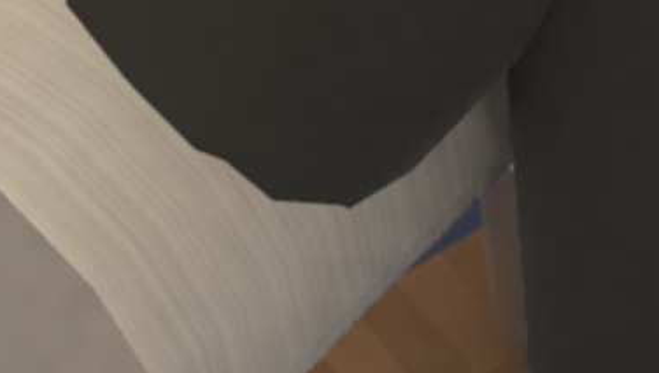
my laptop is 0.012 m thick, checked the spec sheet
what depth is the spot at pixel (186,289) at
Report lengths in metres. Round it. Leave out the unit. 0.88
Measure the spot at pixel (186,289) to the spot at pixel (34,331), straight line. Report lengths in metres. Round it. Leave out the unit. 0.03
